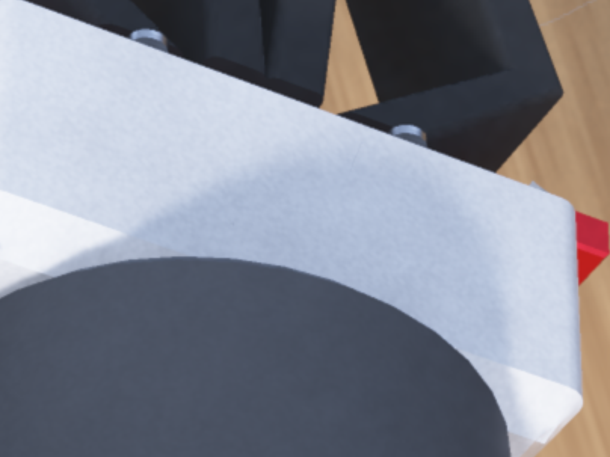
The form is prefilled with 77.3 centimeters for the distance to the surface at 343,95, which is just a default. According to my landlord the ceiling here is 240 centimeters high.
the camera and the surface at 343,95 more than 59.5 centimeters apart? Yes
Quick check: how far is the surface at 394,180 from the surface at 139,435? 6.2 centimeters
